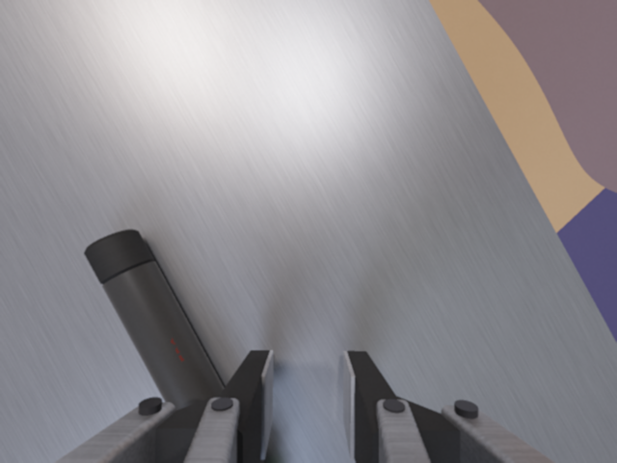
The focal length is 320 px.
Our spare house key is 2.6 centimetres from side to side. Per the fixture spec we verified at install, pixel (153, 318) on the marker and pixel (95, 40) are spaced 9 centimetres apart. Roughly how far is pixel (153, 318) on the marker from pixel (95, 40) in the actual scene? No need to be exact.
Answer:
9 centimetres
